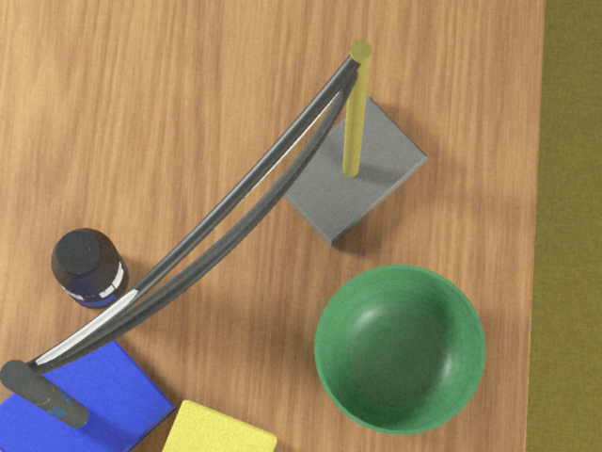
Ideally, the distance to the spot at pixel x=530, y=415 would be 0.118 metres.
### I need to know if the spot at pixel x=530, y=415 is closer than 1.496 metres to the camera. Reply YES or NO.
NO

